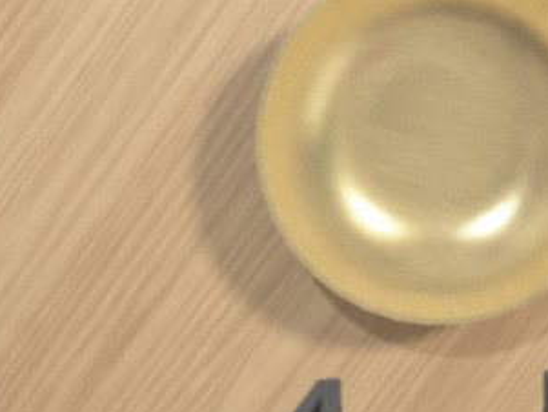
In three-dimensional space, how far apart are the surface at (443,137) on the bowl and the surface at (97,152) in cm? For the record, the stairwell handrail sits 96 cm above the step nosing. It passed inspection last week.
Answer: Going straight from the surface at (443,137) on the bowl to the surface at (97,152) covers 18 cm.
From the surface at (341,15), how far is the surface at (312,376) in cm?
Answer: Taking depth into account, the surface at (341,15) and the surface at (312,376) are 19.6 cm apart.
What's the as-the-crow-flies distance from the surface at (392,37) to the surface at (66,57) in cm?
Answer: A straight line from the surface at (392,37) to the surface at (66,57) would be 16.7 cm long.
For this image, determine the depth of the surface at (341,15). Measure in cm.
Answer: Along the camera's viewing axis, the surface at (341,15) is 36.1 cm out.
